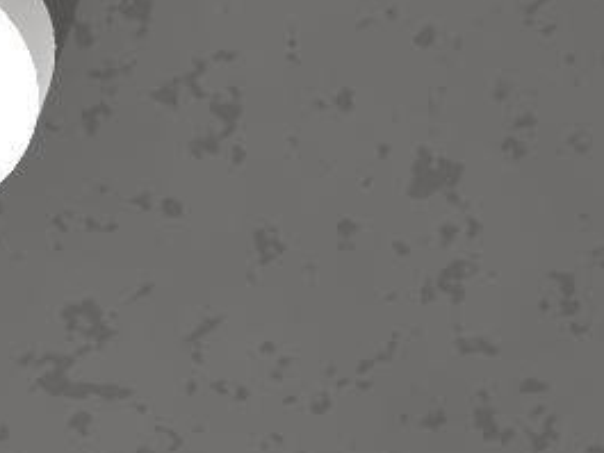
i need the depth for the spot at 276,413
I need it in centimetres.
26.3
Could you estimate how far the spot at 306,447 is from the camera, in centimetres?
26.6
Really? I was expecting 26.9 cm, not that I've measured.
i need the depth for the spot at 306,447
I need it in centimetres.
26.6
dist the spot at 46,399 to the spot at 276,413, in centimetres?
4.3
